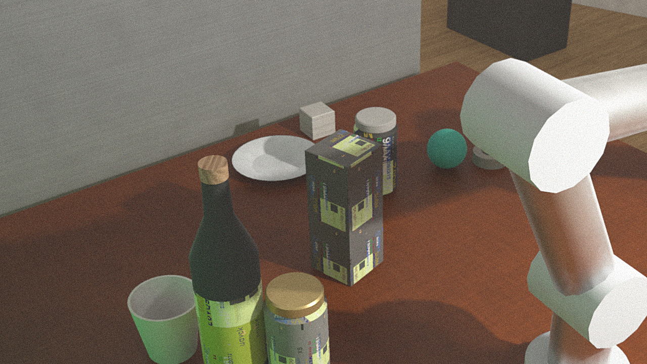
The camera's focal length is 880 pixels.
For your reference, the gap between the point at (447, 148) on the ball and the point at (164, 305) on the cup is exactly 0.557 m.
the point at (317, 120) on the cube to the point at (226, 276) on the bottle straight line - 0.666 m
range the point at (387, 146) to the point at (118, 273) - 0.453 m
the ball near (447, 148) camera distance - 1.46 m
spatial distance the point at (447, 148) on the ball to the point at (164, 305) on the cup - 0.557 m
